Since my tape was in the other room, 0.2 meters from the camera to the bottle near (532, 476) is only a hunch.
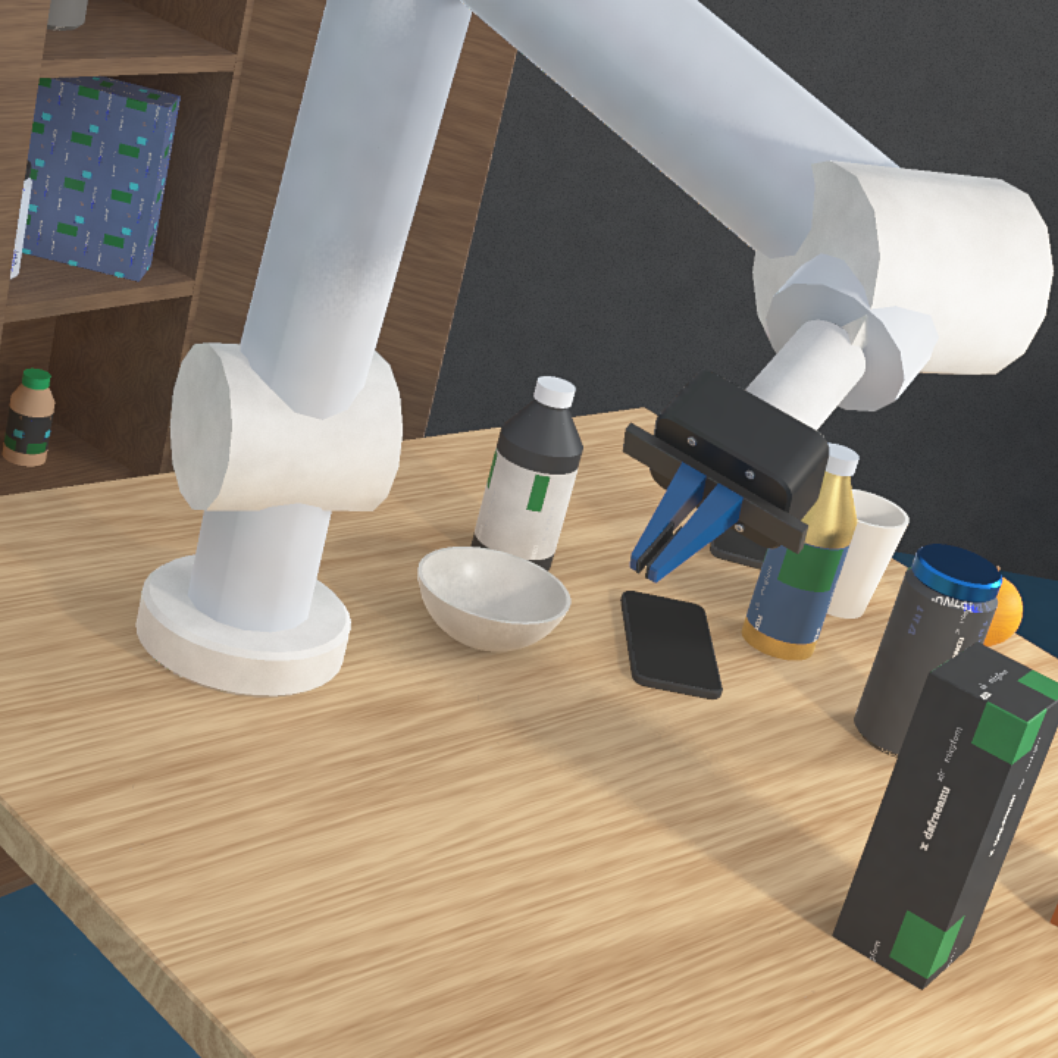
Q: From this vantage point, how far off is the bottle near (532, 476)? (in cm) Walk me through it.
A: Real span: about 14.2 cm
Opposite edges: (510, 553), (558, 378)
Span in pixels = sqrt((558 - 510)^2 + (553 - 378)^2) = 181 px
Focal length: about 2120 px
Distance from the camera = focal length * real span / span in pixels = 2120 * 14.2 / 181 = 166.3 cm
